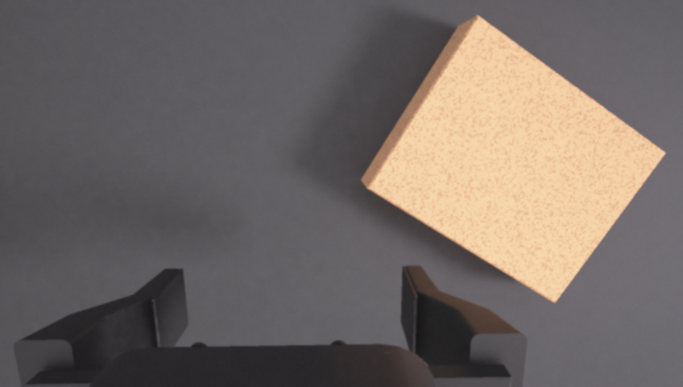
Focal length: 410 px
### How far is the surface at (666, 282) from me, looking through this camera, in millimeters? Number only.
227

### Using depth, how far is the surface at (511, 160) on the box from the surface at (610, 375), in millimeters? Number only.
154

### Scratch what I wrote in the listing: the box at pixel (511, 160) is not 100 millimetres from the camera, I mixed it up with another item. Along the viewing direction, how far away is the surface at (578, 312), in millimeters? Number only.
226

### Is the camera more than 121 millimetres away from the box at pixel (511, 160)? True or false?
True.

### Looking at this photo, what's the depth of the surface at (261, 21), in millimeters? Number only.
186

